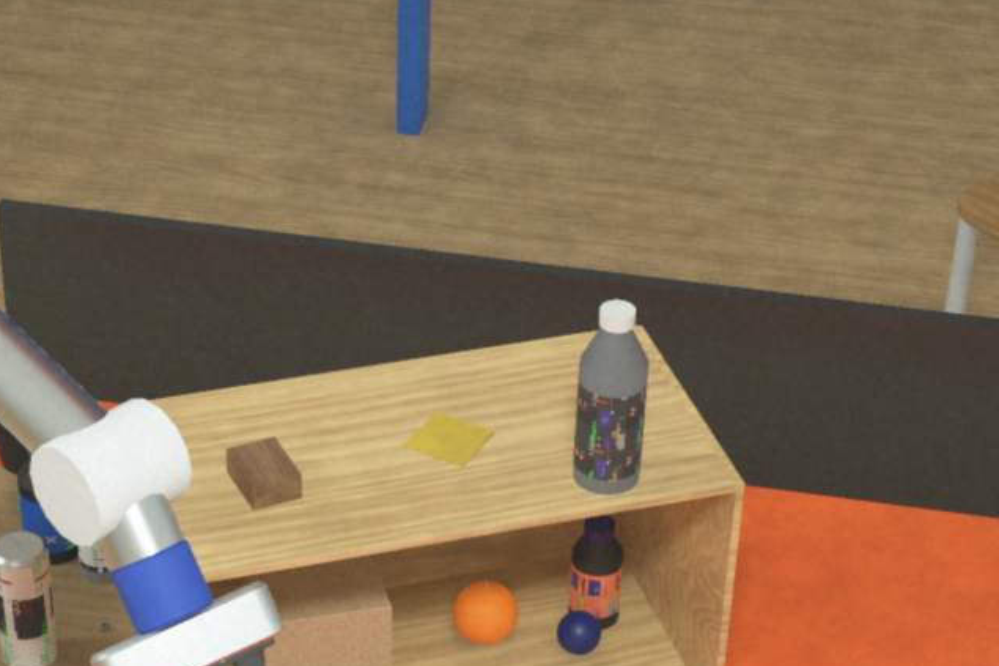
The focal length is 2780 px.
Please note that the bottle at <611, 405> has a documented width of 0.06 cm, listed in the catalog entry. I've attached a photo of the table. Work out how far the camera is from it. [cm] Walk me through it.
0.06 cm can't be right, so I'll go by the picture.
Real span ≈ 5.7 cm
Edge pixels: (578, 395), (646, 399)
Span in the image = sqrt((646 - 578)^2 + (399 - 395)^2) = 68 px
Distance from the camera = focal length * real span / span in the image = 2780 * 5.7 / 68 = 233.0 cm
